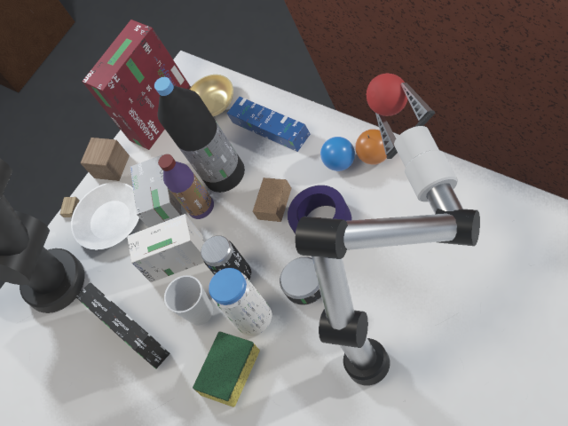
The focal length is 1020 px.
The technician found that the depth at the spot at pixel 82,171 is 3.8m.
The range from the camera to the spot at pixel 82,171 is 3.8m.
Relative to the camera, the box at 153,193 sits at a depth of 2.4m.
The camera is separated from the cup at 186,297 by 2.3m.
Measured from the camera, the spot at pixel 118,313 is 2.3m away.
